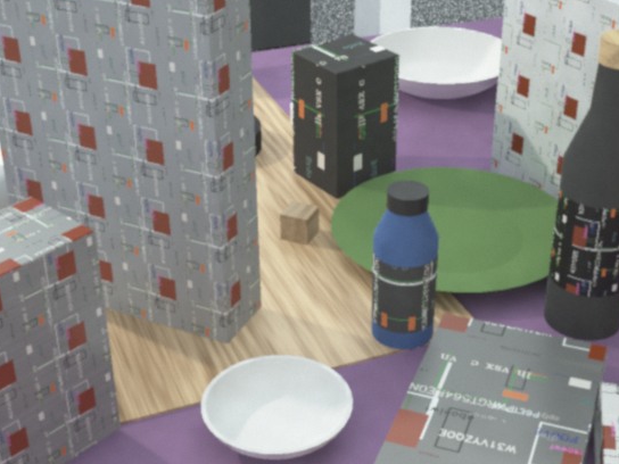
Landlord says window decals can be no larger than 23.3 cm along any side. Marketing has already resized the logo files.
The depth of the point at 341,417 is 70.4 cm.
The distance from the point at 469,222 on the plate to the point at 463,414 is 29.3 cm.
